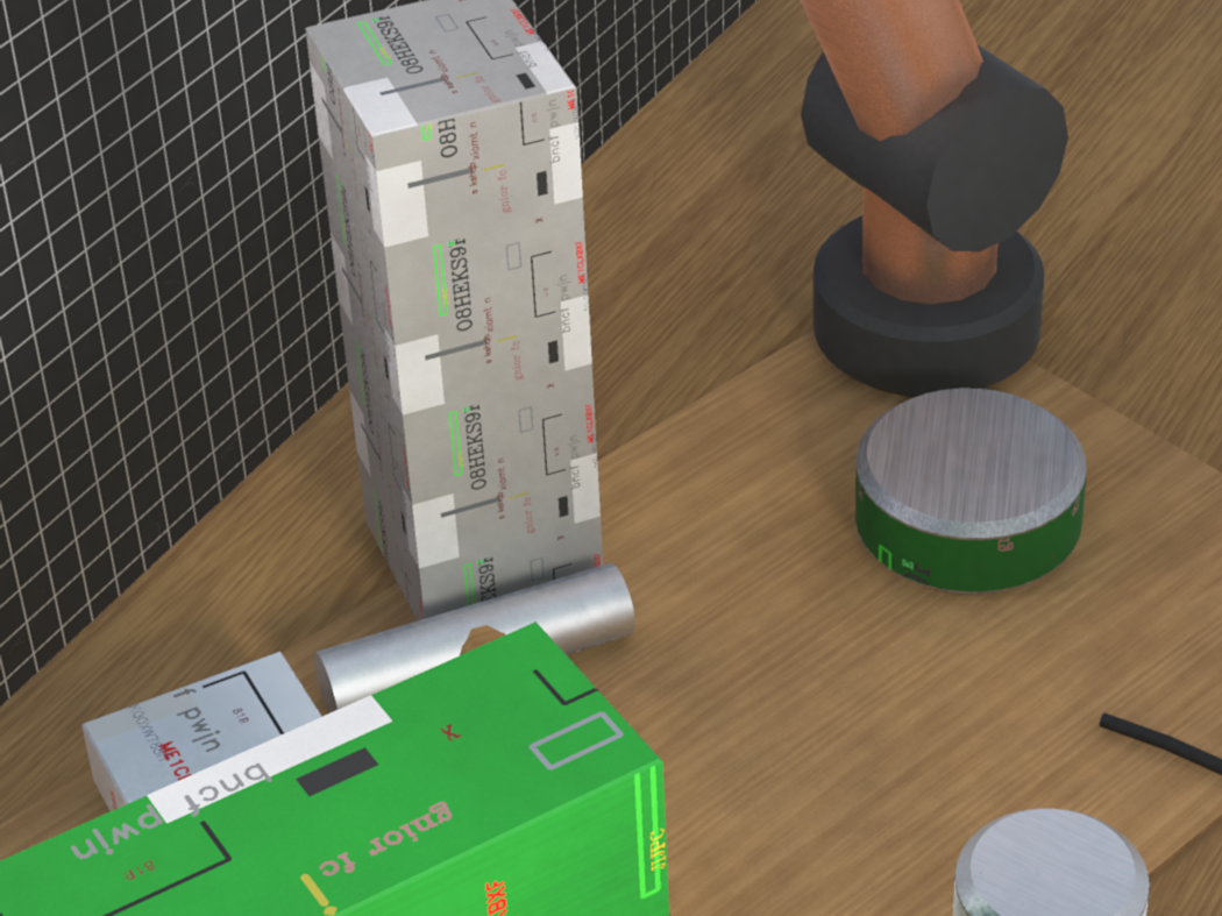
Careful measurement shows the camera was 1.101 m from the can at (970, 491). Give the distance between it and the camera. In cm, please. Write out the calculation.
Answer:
Depth = 110.1 cm (from the question)
So the depth is 110.1 cm.
